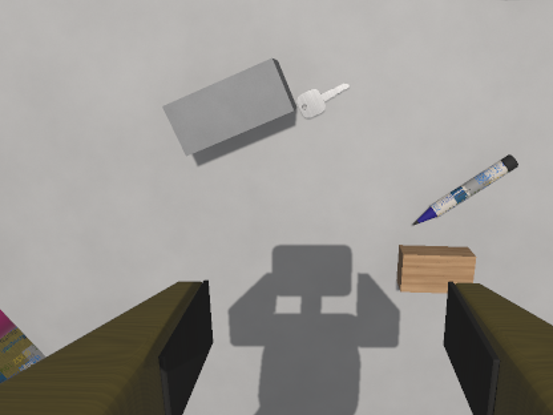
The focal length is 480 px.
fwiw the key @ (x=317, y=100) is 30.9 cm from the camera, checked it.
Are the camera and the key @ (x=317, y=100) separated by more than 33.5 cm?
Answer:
No.
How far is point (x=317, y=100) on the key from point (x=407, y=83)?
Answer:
5.9 cm.
